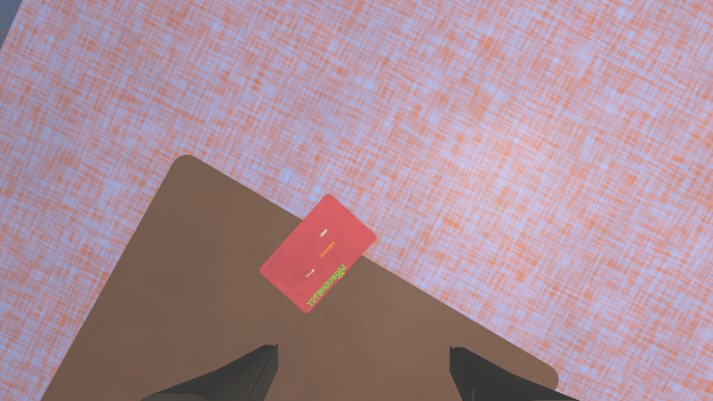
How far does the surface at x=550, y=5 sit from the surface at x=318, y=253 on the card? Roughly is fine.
roughly 27 centimeters
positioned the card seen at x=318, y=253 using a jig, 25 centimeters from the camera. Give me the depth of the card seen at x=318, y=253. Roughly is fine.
25 centimeters
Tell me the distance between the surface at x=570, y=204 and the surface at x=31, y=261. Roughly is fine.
roughly 42 centimeters
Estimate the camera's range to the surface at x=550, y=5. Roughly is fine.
roughly 24 centimeters
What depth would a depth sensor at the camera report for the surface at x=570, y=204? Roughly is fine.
roughly 25 centimeters
